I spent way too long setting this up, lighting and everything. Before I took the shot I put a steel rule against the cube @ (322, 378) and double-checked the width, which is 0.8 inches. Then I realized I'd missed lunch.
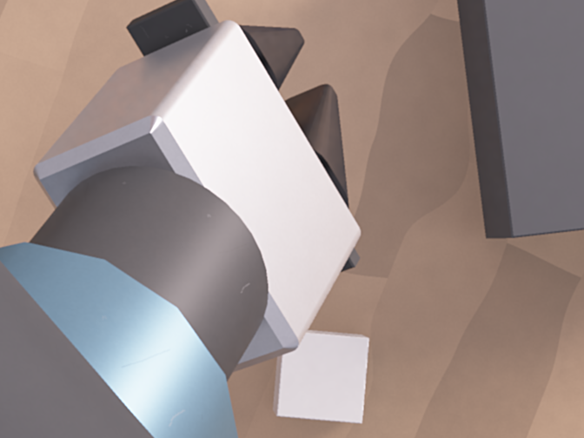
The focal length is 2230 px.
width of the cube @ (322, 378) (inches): 0.8
